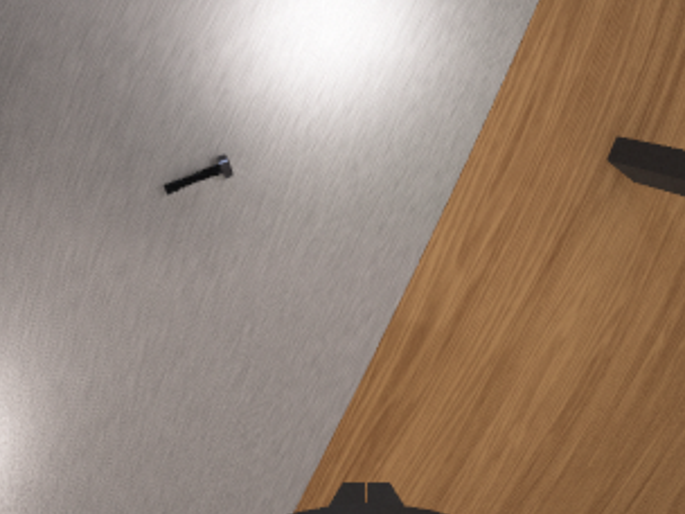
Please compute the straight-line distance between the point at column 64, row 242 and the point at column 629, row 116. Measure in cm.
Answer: 161.6 cm
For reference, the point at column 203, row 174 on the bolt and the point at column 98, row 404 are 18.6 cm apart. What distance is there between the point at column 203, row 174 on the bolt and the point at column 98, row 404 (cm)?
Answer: 18.6 cm
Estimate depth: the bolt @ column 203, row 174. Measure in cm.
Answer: 31.2 cm
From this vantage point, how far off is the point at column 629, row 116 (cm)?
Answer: 142.7 cm
